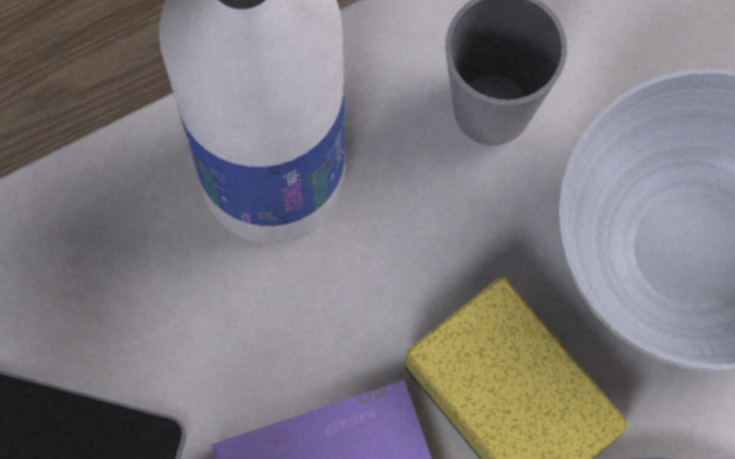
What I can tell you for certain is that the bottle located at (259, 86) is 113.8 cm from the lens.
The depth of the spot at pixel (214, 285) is 145.4 cm.
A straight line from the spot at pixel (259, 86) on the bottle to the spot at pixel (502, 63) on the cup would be 38.7 cm long.
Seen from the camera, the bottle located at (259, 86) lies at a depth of 113.8 cm.
